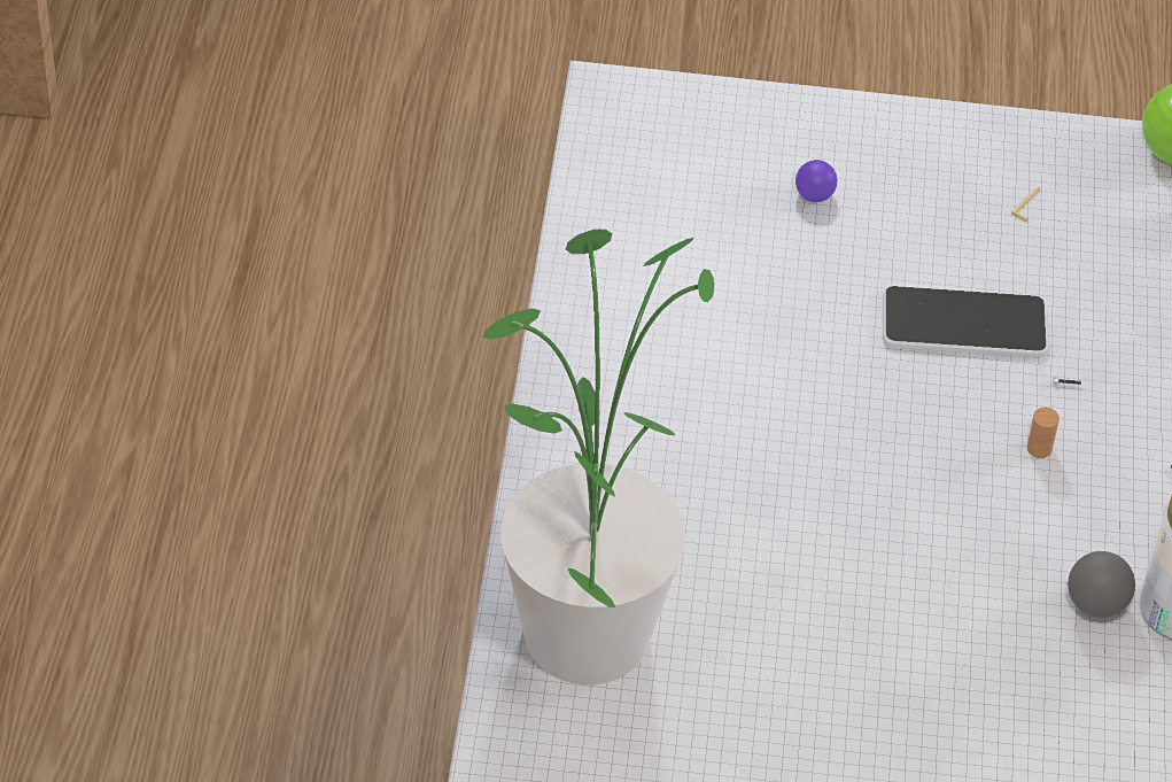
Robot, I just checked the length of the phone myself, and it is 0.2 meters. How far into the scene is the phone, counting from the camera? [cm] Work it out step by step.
Real size ~ 20.0 cm (as stated)
Edges: (882, 315), (1046, 327)
Size in pixels = sqrt((1046 - 882)**2 + (327 - 315)**2) = 164 px
Focal length ~ 3200 px
Distance = focal length * real size / size in pixels = 3200 * 20.0 / 164 = 390.2 cm
